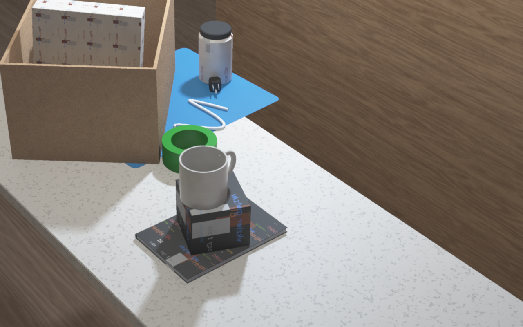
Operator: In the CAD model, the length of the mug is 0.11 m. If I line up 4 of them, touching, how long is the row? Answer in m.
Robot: 0.44 m.
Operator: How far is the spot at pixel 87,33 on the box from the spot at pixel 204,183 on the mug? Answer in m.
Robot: Roughly 0.45 m.
